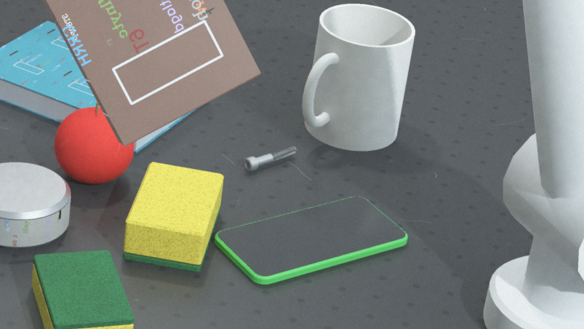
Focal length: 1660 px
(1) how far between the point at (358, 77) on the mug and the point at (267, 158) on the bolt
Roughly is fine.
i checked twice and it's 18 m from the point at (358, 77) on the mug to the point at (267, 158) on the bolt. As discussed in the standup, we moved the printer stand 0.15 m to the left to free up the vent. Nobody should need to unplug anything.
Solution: Roughly 0.1 m. The 18 m figure must have the wrong number or unit.
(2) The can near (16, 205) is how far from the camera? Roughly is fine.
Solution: Roughly 1.3 m from the viewpoint.
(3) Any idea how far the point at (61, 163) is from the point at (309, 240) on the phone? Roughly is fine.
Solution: Roughly 0.2 m.
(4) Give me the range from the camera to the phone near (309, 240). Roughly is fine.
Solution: 1.4 m.
